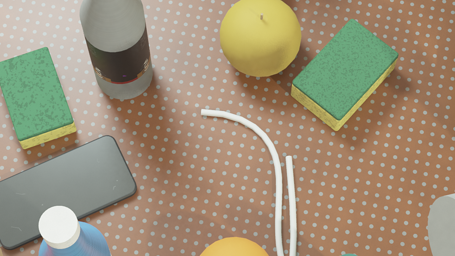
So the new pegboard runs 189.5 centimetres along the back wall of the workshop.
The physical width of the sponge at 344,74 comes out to 6.8 centimetres.
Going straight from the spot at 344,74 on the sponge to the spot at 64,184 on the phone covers 30.3 centimetres.
